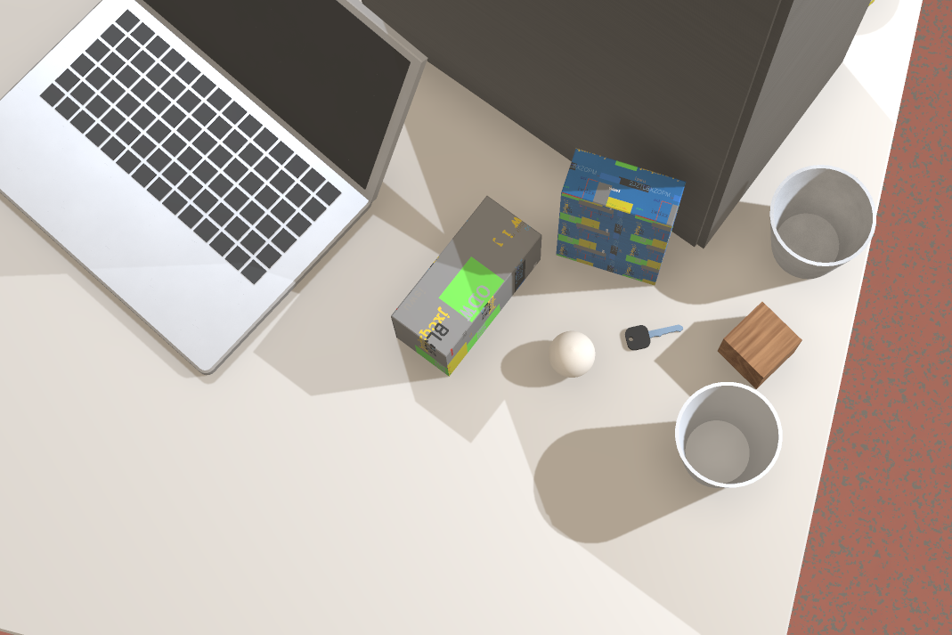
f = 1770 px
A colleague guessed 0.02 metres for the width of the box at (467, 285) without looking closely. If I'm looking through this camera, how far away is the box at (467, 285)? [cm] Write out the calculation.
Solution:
Real size ≈ 7.2 cm
Endpoints: (435, 260), (500, 310)
Size in pixels = √((500 − 435)² + (310 − 260)²) = 82 px
Distance = focal length × real size / size in pixels = 1770 × 7.2 / 82 = 155.4 cm
